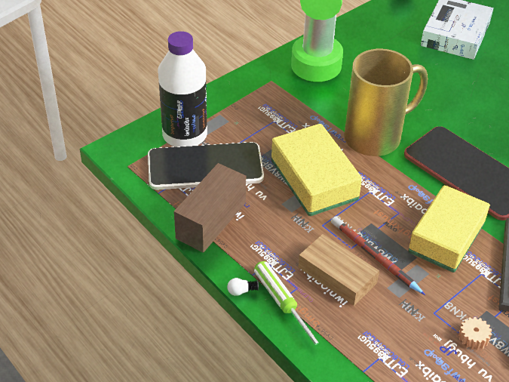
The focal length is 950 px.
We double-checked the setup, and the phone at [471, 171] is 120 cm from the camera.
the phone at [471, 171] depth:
120 cm
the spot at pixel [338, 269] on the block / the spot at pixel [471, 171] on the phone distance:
25.1 cm
